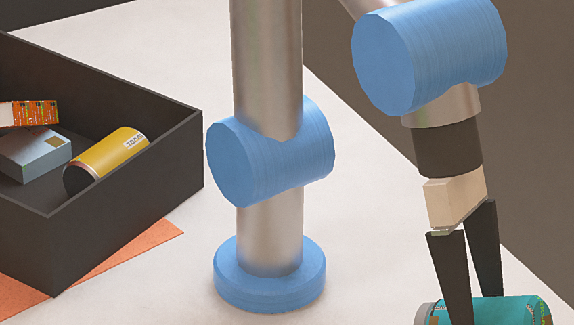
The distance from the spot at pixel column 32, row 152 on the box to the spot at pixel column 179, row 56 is 0.37 m.
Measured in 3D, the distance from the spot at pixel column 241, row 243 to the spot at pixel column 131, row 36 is 0.66 m.
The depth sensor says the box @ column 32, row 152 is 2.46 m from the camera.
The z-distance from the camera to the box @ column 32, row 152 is 2.46 m.
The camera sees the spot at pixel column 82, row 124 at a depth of 2.54 m.
